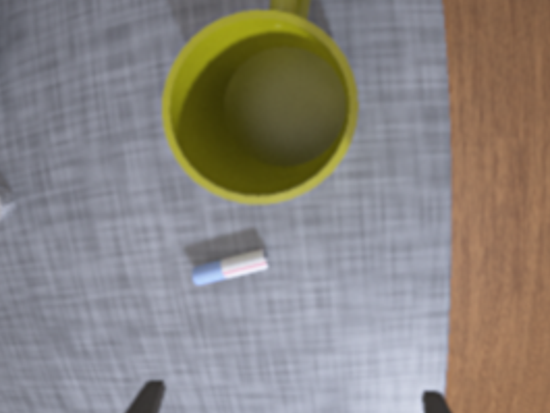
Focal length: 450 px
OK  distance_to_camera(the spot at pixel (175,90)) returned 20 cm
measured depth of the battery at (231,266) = 31 cm.
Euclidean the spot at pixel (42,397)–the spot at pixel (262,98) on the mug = 35.2 cm.
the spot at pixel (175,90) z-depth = 20 cm.
